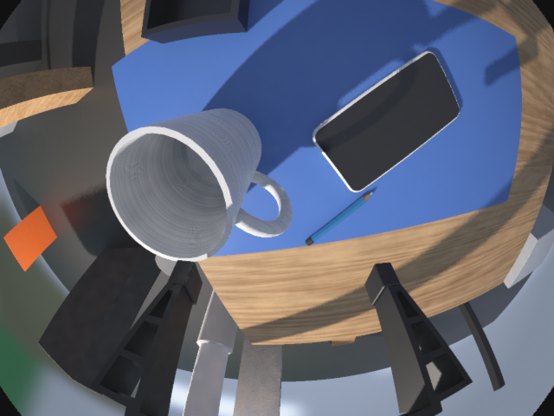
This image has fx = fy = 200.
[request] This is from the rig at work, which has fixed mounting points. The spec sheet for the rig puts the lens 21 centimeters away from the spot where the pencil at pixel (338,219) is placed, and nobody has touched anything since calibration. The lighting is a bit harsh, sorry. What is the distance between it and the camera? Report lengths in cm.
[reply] 21 centimeters, going by the figure you gave.
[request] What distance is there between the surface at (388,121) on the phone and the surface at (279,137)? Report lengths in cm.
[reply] It comes to 10.2 centimeters.
